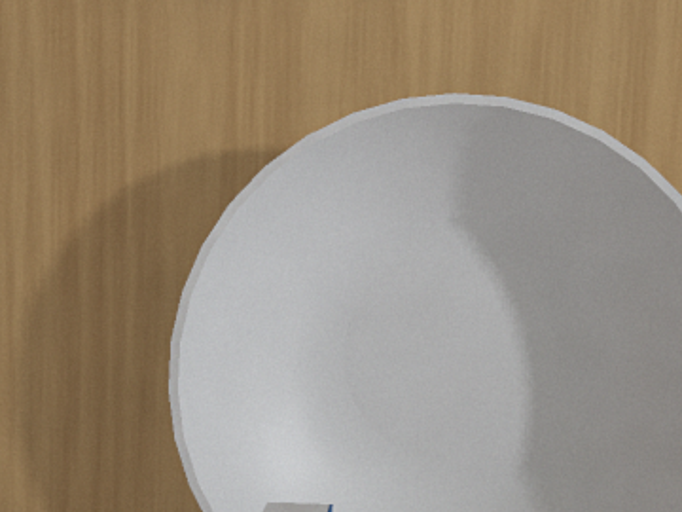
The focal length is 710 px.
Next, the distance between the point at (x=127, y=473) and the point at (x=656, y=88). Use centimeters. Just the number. 24.6
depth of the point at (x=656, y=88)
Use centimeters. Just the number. 24.8
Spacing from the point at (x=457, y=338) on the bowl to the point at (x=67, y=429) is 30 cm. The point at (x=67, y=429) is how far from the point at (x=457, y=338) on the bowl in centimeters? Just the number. 30
